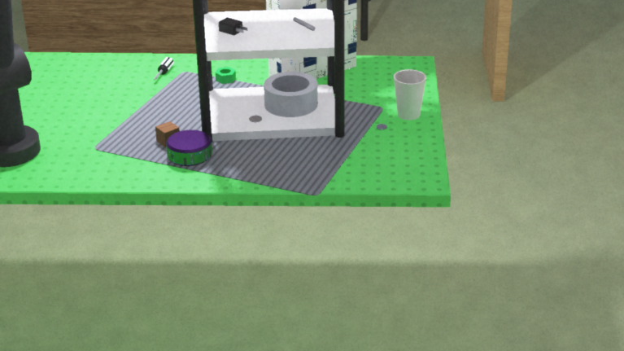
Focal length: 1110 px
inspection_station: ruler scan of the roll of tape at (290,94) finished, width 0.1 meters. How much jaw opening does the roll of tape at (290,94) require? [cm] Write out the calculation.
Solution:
True size = 10.0 cm (as stated)
There's nothing to calculate: the width is 10.0 cm.
